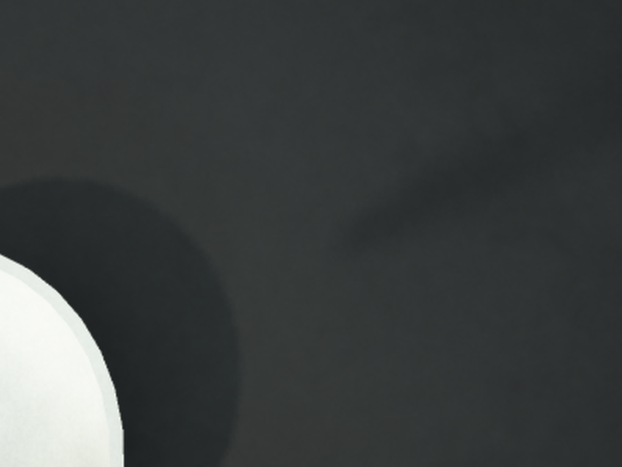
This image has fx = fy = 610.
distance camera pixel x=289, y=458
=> roughly 155 millimetres
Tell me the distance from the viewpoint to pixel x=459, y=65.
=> roughly 170 millimetres
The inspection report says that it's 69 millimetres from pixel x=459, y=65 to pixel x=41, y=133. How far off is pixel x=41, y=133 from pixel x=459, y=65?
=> 69 millimetres
